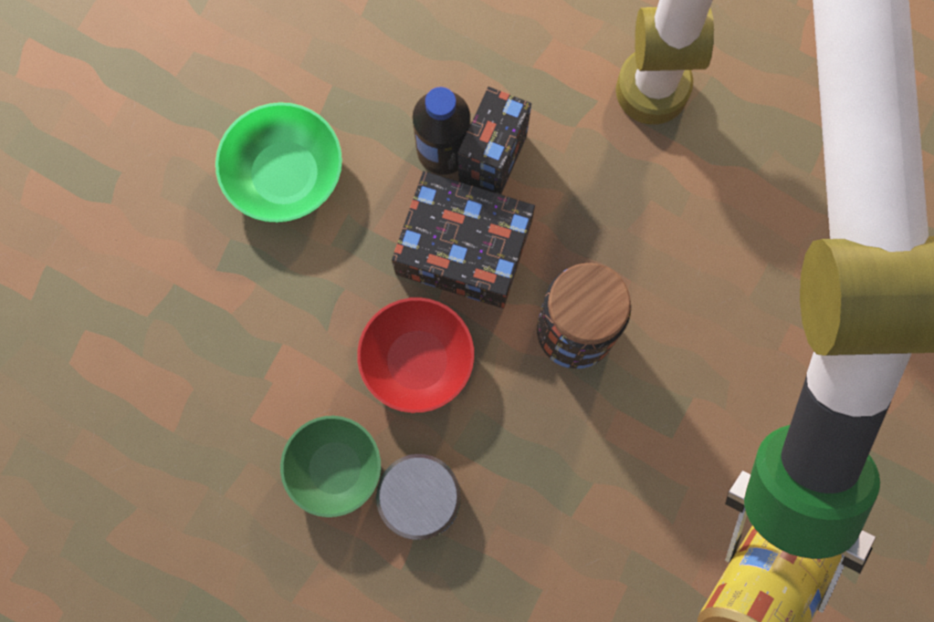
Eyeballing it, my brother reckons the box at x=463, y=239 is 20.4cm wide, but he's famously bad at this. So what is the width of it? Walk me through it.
Depth ~ 104.8 cm
Endpoints: (405, 221), (519, 257)
Size in pixels = sqrt((519 - 405)**2 + (257 - 221)**2) = 120 px
Focal length ~ 1010 px
True size = depth * size in pixels / focal length = 104.8 * 120 / 1010 = 12.5 cm
